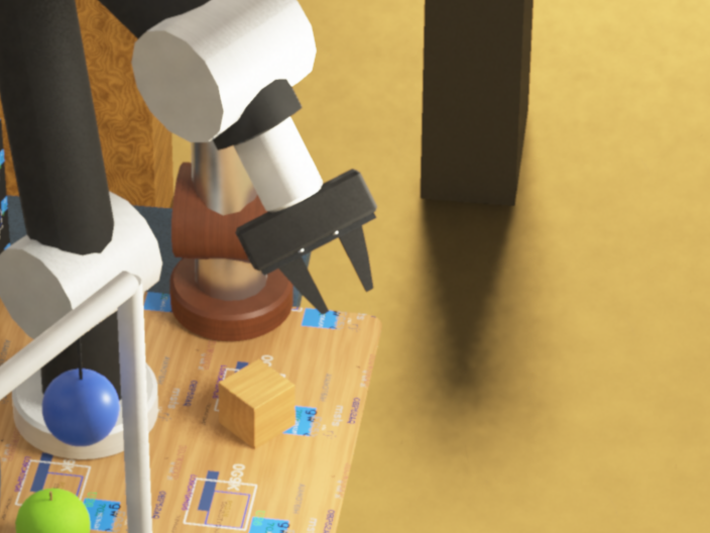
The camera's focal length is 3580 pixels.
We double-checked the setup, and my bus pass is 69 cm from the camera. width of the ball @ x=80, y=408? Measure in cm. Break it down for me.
Distance from the camera ≈ 305.1 cm
Opposite edges: (41, 408), (118, 408)
Size in pixels = 118 − 41 = 77 px
Physical size = distance from the camera × size in pixels ÷ focal length = 305.1 × 77 ÷ 3580 = 6.6 cm
